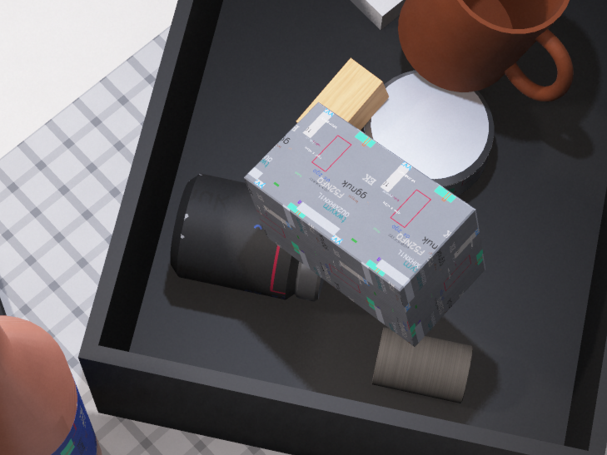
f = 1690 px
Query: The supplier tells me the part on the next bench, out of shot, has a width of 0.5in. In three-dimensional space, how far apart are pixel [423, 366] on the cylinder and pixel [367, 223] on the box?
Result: ~5.3in
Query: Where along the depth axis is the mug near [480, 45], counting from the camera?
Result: 40.8in from the camera.
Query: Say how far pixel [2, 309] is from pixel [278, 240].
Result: It comes to 7.6in.
